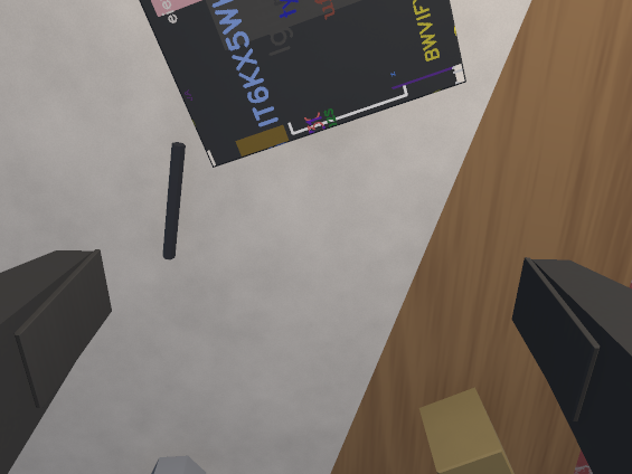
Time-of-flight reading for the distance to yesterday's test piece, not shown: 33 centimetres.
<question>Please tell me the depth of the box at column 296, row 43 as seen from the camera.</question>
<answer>about 18.8 centimetres</answer>
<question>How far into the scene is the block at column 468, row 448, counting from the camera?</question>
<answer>about 31.8 centimetres</answer>
